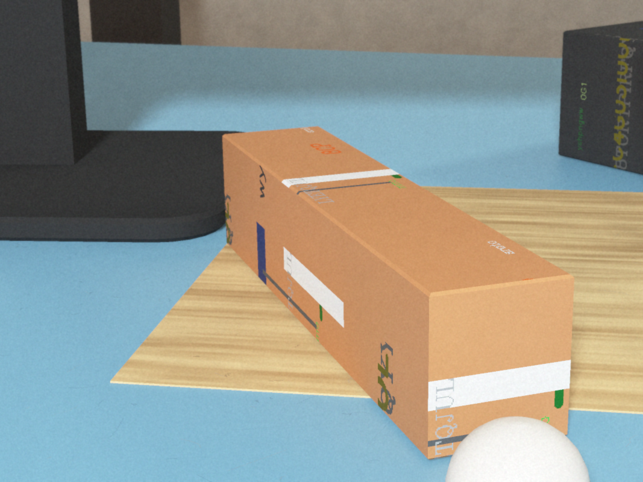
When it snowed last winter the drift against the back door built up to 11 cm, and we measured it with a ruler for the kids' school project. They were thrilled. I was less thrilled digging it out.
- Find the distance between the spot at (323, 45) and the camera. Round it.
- 355 cm
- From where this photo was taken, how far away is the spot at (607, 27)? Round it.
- 62 cm
